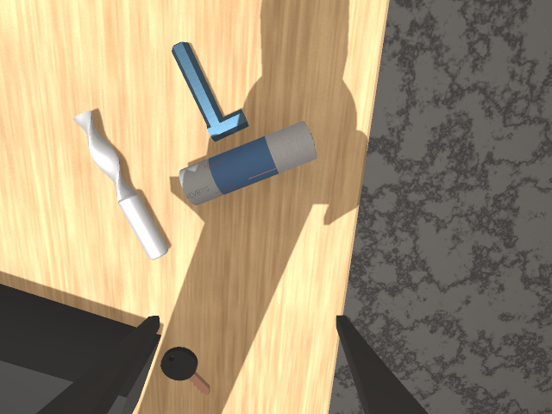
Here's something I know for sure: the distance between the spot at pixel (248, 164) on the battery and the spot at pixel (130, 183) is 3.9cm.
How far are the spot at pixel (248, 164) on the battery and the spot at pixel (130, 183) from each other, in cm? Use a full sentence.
The distance from the spot at pixel (248, 164) on the battery to the spot at pixel (130, 183) is 3.9cm.
